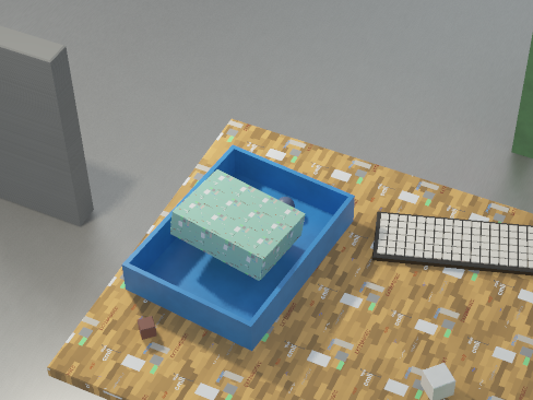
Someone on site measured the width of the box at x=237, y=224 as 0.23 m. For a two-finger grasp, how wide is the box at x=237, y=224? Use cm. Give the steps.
Physical size ~ 23.0 cm (your figure)
There's nothing to calculate: the width is 23.0 cm.
